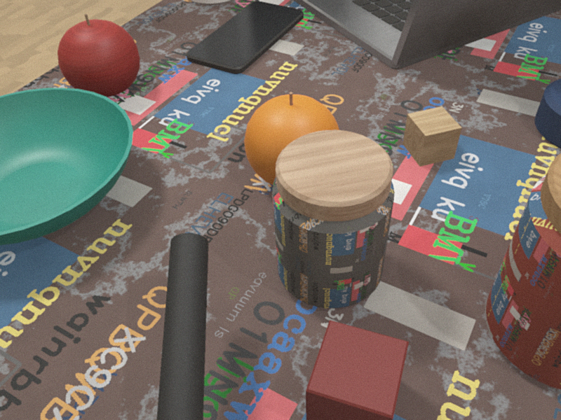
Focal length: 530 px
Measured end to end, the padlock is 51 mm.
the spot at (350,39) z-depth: 594 mm
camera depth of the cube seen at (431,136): 419 mm
